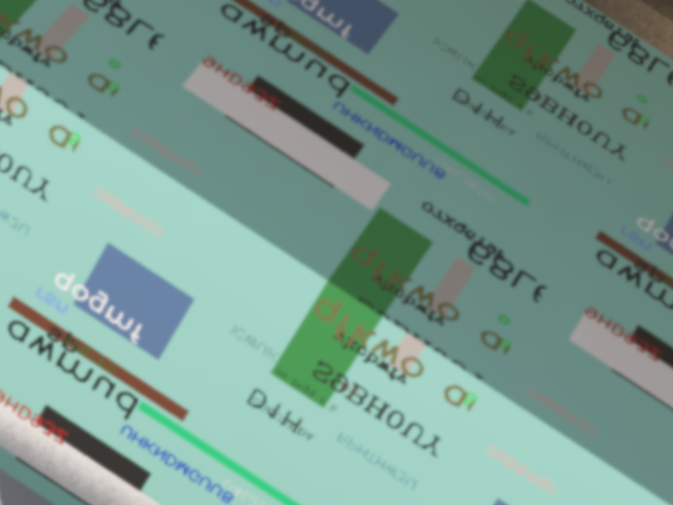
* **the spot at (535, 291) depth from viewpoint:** 0.533 m
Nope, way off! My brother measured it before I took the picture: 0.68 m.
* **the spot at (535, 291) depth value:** 0.68 m
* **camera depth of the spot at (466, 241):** 0.681 m
